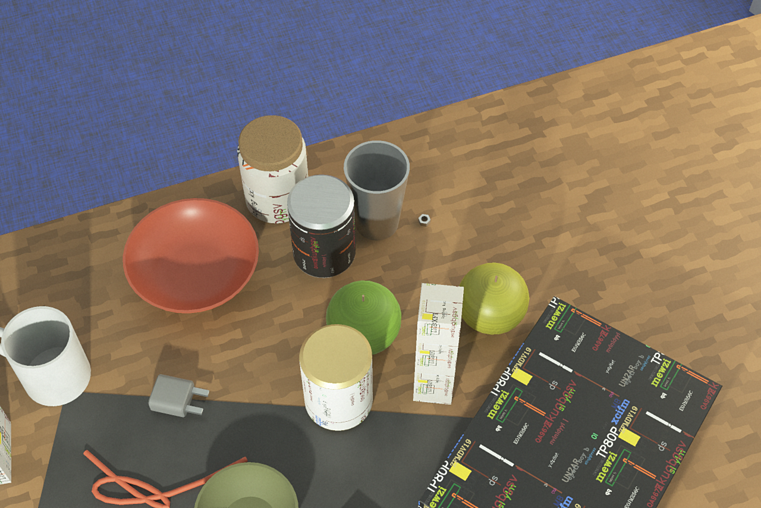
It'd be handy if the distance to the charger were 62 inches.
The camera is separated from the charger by 49 inches.
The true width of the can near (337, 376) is 2.8 inches.
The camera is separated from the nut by 54.9 inches.
